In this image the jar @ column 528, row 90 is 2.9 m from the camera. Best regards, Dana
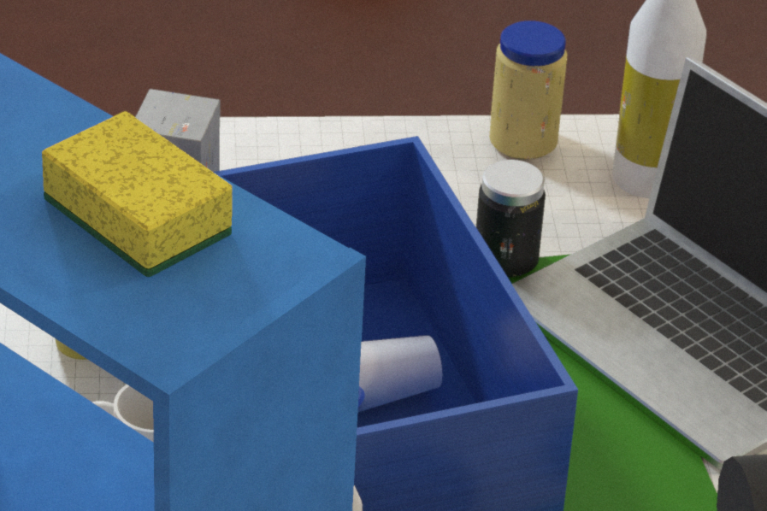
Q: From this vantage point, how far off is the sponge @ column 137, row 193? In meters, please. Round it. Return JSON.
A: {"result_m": 1.8}
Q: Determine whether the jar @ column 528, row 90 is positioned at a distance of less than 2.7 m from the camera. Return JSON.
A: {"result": false}
